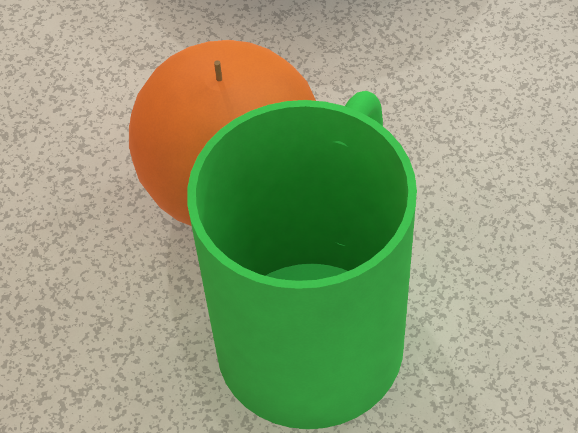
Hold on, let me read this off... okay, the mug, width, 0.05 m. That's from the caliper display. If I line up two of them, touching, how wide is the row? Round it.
It works out to 0.1 m.
